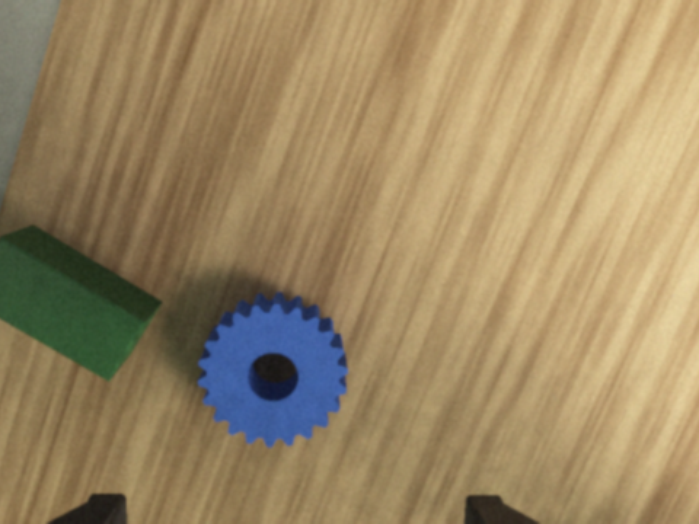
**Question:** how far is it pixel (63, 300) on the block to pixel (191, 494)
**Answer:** About 92mm, straight-line.

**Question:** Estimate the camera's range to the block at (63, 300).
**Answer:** About 227mm from the camera.

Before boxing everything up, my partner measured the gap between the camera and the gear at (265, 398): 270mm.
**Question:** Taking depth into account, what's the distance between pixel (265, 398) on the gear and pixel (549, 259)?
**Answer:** It comes to 119mm.

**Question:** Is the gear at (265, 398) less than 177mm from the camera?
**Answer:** nope

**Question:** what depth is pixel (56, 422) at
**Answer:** That's 286mm.

